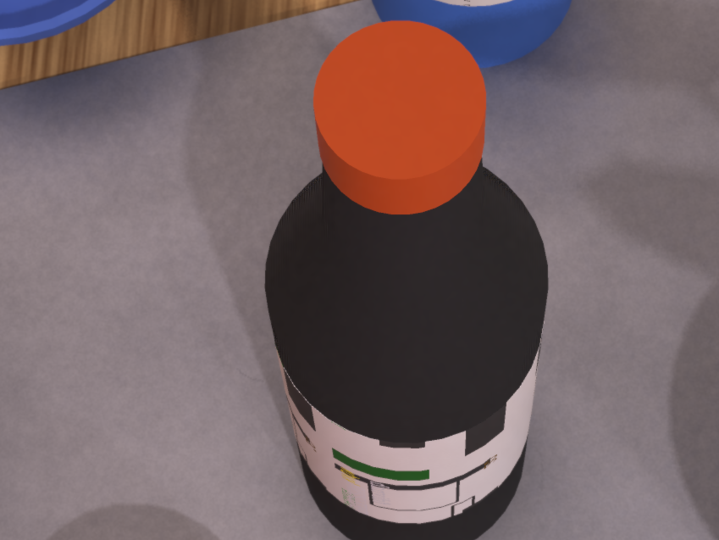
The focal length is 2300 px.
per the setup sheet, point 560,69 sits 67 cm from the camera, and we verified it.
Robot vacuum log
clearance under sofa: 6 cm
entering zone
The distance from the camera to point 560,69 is 67 cm.
